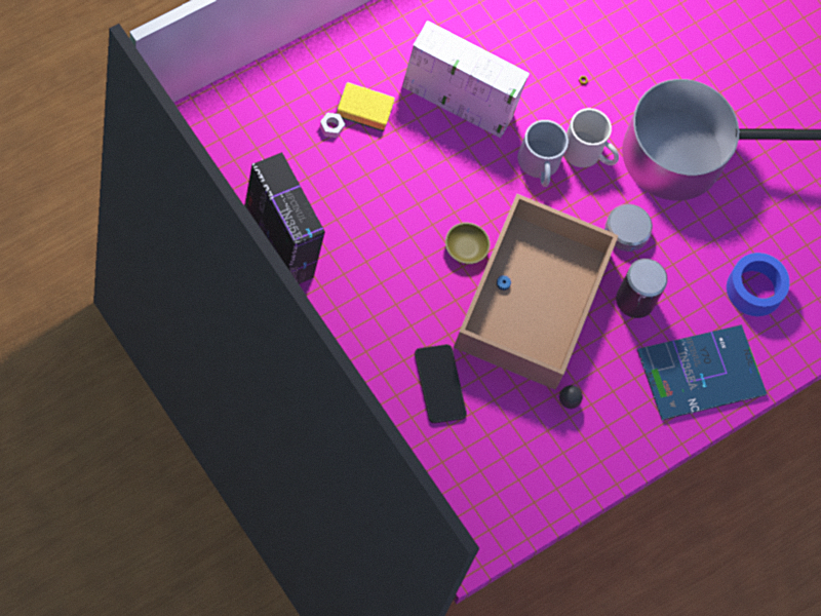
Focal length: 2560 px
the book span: 0.21 m
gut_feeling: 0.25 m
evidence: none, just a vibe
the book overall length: 0.21 m
